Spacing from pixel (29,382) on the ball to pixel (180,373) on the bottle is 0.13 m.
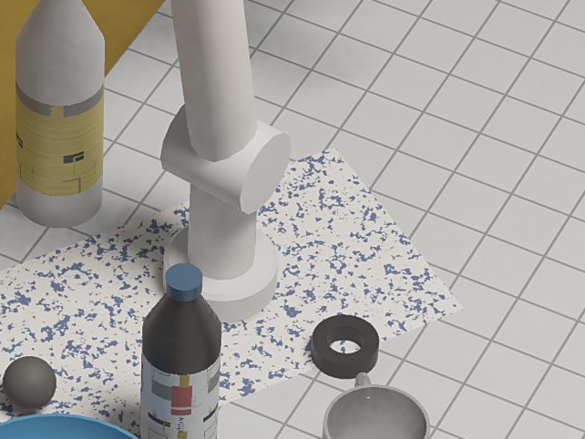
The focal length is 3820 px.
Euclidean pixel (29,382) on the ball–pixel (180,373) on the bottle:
0.13 m
